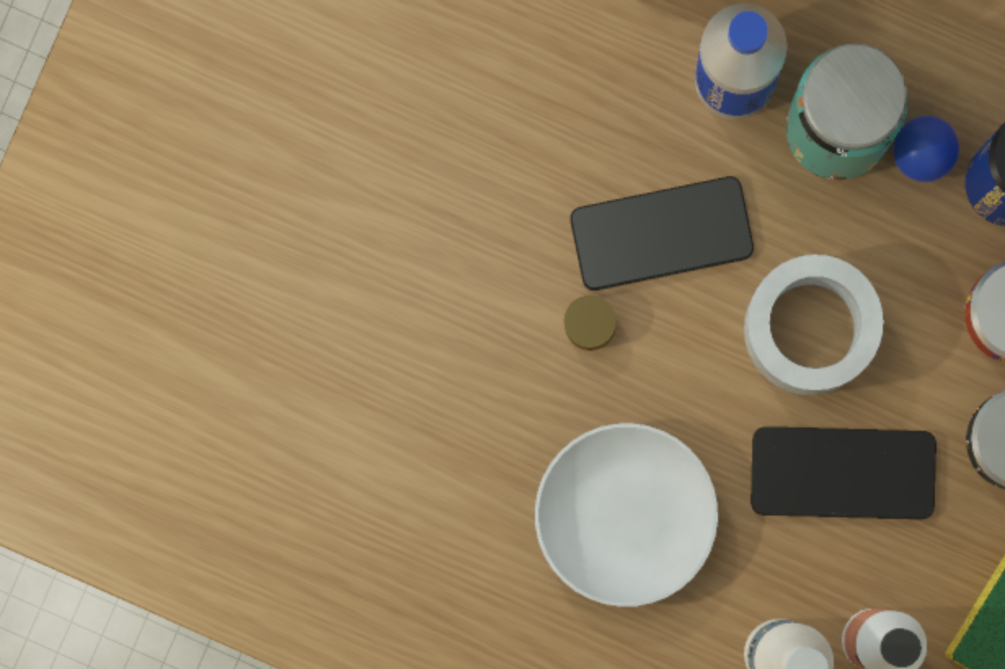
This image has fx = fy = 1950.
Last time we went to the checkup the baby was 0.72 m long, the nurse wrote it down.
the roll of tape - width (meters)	0.12
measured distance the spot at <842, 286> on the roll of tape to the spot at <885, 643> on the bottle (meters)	0.31
